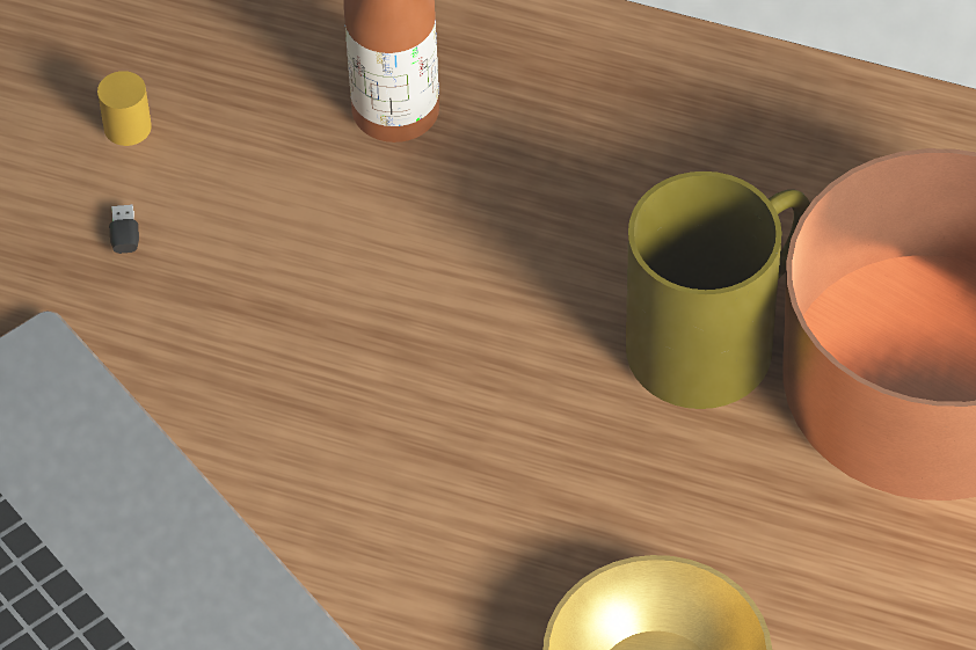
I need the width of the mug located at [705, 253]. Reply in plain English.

0.3 feet

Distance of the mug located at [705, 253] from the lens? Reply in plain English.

Somewhere near 6.7 feet.

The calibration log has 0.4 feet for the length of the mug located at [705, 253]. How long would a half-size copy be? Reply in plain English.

That would be 0.2 feet.

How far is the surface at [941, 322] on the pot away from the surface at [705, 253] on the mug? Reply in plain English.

0.4 feet

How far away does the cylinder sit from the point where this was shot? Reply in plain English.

The camera is 6.4 feet from the cylinder.

